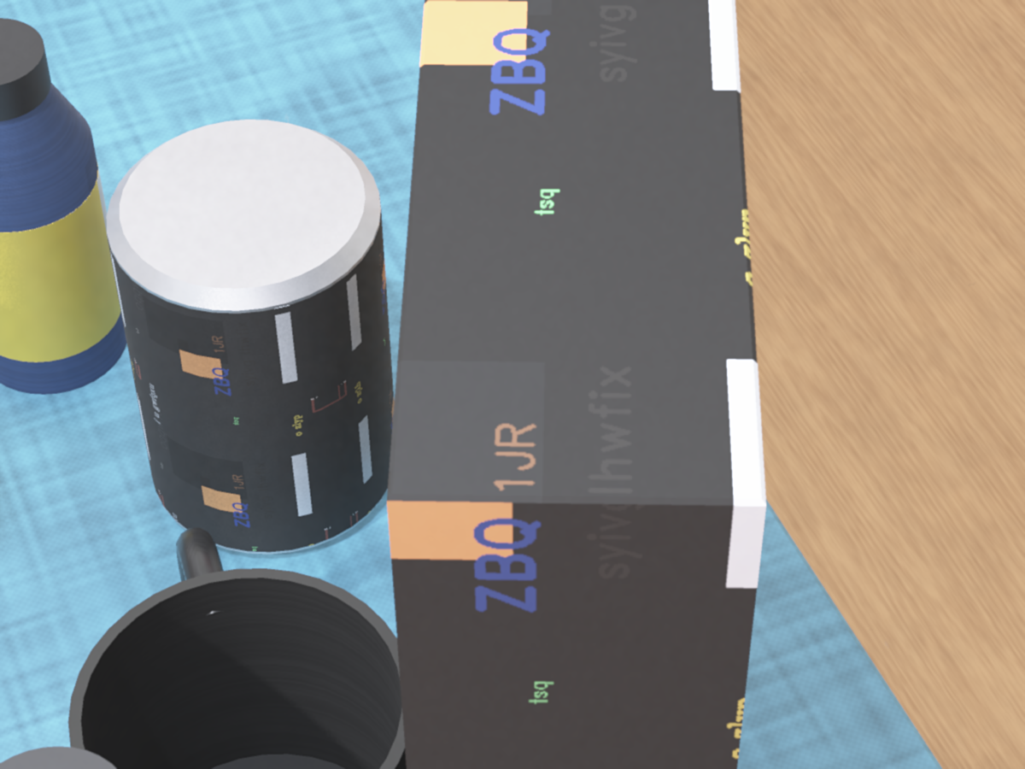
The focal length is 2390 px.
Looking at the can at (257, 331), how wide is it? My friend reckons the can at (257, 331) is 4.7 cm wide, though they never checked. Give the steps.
Depth ~ 66.2 cm
Endpoints: (127, 346), (389, 327)
Apparent size = sqrt((389 - 127)**2 + (346 - 327)**2) = 263 px
Real size = depth * apparent size / focal length = 66.2 * 263 / 2390 = 7.3 cm
